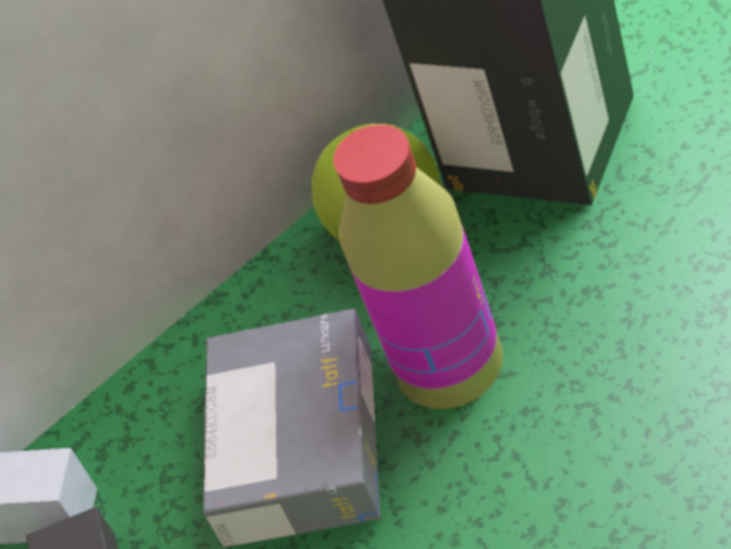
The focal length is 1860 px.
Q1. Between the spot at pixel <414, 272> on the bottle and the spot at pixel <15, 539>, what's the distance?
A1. 22.4 cm.

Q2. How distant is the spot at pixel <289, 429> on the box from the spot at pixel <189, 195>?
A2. 12.8 cm.

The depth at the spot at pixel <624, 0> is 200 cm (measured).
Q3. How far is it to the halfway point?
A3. 100 cm.

